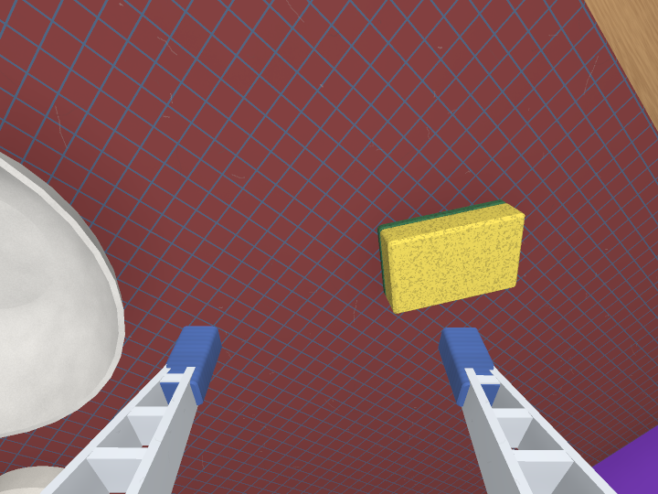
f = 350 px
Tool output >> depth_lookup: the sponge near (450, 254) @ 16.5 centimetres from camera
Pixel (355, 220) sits 17.1 centimetres from the camera.
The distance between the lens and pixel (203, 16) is 12.5 centimetres.
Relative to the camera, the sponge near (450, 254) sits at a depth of 16.5 centimetres.
